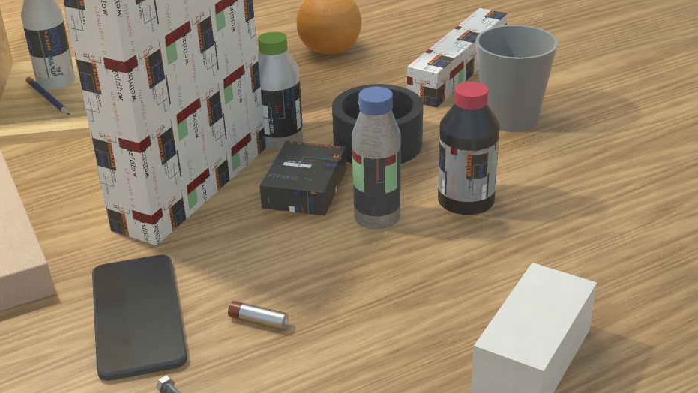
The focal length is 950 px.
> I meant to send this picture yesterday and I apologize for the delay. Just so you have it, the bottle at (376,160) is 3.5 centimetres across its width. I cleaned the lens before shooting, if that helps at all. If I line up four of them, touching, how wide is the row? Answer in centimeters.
14 centimetres
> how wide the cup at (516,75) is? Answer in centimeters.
5.8 centimetres
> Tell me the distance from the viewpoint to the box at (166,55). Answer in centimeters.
68.5 centimetres
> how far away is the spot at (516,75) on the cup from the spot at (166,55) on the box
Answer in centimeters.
30.5 centimetres
